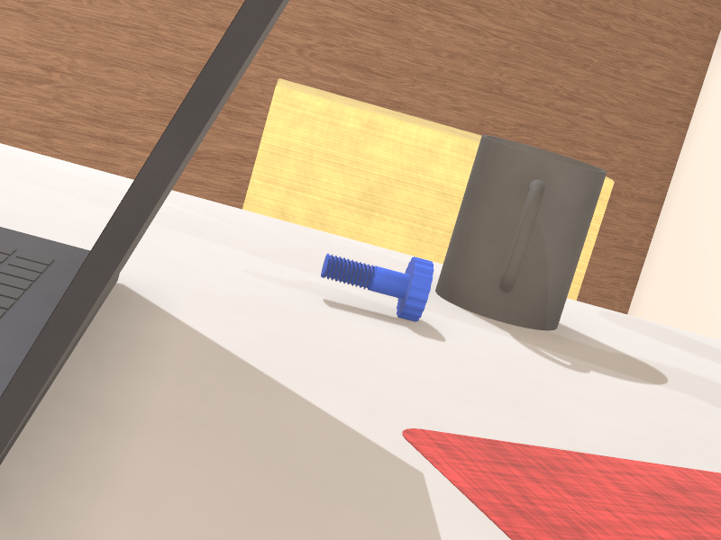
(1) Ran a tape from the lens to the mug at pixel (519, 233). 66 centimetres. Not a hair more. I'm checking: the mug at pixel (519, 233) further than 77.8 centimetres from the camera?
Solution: no
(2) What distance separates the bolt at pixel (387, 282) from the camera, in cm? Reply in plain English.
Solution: The range from the camera to the bolt at pixel (387, 282) is 62.5 centimetres.
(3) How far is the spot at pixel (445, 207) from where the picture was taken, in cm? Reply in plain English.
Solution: Seen from the camera, the spot at pixel (445, 207) lies at a depth of 253.3 centimetres.
